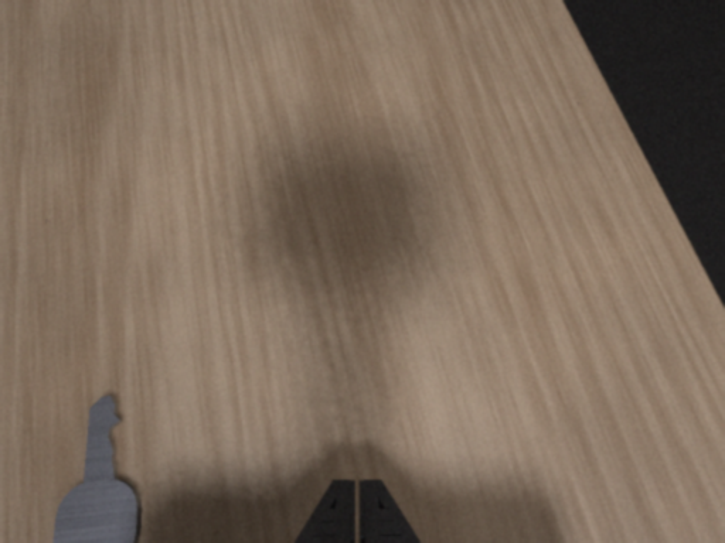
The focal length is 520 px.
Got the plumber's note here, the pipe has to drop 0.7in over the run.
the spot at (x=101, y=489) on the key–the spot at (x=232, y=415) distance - 1.5in
